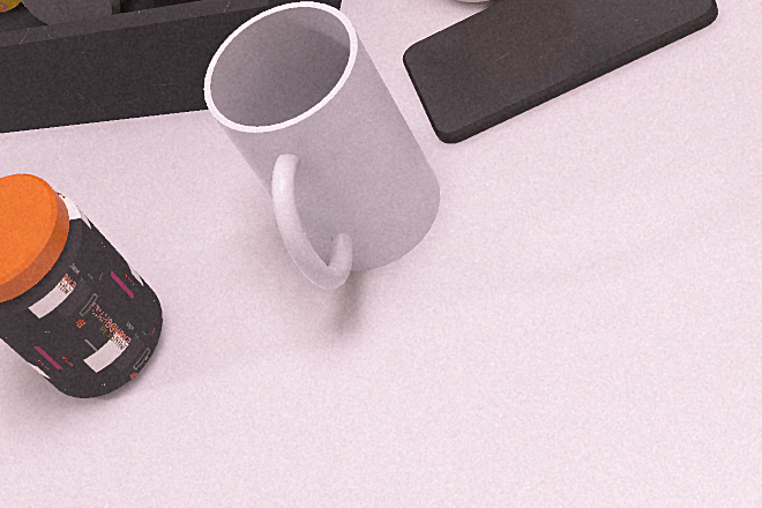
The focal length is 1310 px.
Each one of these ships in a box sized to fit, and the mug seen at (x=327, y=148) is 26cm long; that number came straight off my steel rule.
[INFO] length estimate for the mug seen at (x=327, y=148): 26cm
